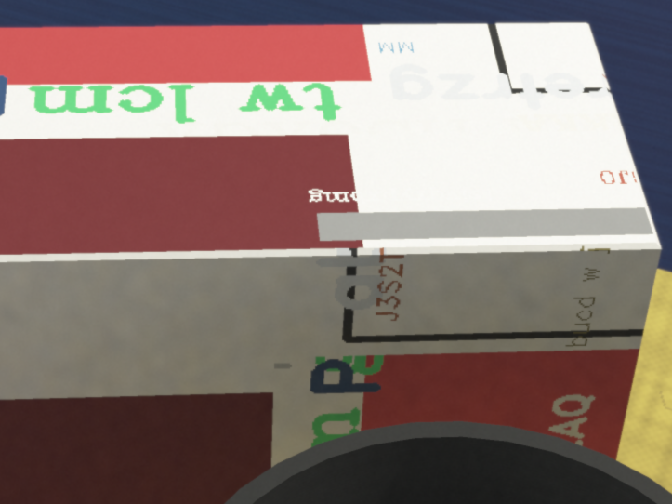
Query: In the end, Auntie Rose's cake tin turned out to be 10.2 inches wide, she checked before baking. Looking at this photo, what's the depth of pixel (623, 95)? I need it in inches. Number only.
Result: 29.6
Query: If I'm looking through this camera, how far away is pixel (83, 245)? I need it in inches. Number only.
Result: 11.4
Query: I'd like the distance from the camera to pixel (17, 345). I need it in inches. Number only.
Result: 11.8
